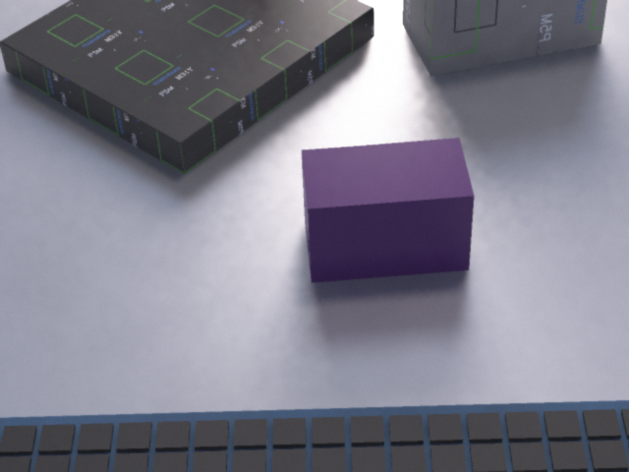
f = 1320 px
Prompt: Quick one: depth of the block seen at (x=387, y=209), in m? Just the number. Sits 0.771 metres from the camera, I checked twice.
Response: 0.771

